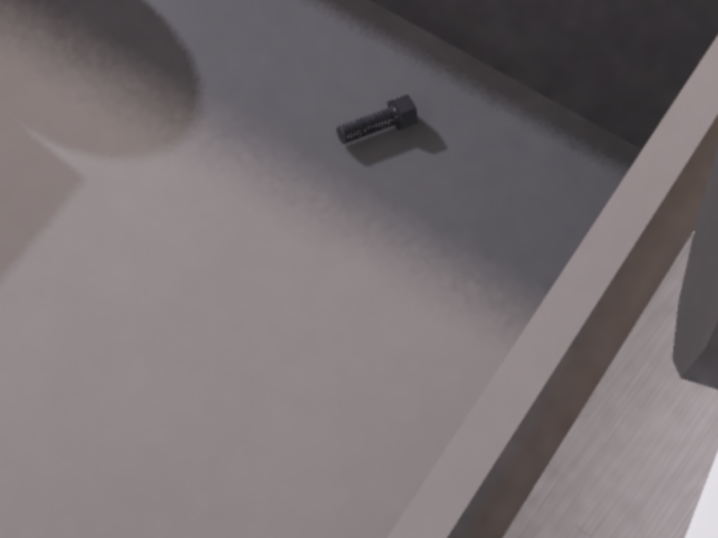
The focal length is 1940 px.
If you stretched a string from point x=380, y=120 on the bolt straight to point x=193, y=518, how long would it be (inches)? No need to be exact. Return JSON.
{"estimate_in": 7}

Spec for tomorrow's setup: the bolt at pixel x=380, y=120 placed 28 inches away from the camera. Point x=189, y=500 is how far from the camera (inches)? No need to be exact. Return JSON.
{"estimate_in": 28}

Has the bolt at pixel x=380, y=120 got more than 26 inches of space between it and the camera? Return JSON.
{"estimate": true}

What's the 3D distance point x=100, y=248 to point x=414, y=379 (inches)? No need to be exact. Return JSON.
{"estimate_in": 5}

